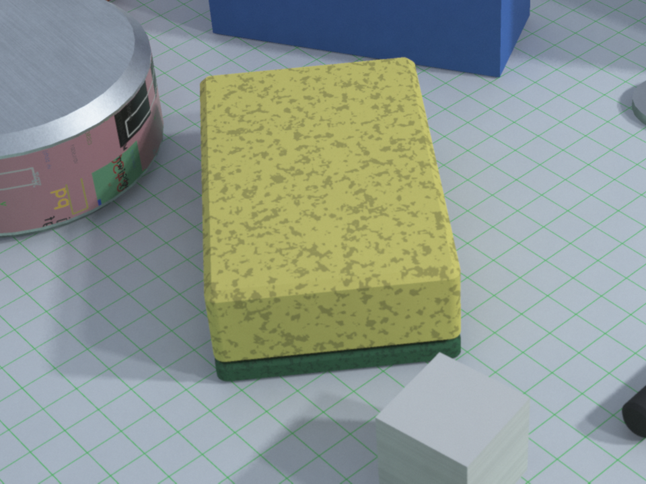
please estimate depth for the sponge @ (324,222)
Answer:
Depth: 35.8 centimeters.
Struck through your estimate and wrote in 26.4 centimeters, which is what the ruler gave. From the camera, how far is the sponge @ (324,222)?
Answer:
I'll go with the given 26.4 centimeters.
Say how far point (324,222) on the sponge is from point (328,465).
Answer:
It comes to 4.4 centimeters.
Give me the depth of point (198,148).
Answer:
32 centimeters from the camera.
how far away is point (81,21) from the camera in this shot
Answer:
31.4 centimeters from the camera.
